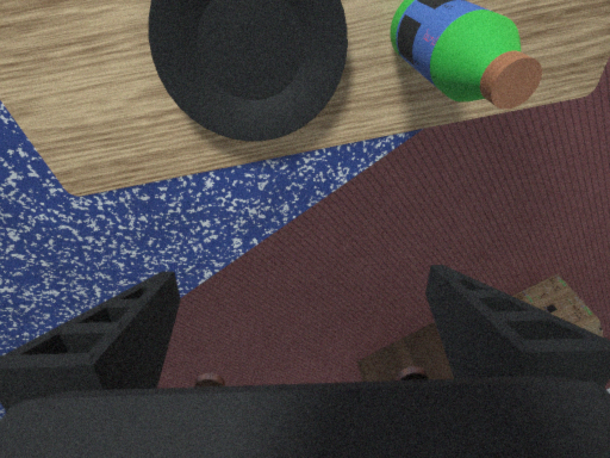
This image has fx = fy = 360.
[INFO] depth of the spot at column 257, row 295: 164.8 centimetres
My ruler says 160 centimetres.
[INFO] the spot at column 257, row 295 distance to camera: 160 centimetres
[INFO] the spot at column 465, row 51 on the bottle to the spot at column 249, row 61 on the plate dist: 16.7 centimetres
